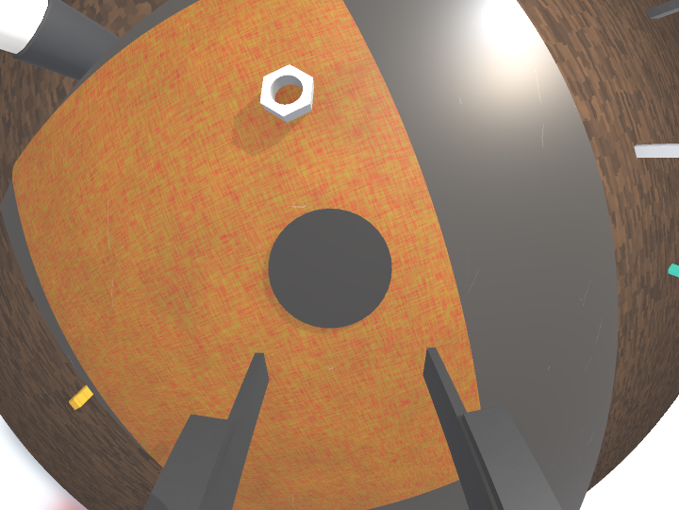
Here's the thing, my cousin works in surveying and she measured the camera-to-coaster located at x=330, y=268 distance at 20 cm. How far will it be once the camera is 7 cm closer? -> 13 cm
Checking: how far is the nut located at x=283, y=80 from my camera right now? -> 17 cm
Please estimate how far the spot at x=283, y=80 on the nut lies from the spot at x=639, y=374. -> 299 cm
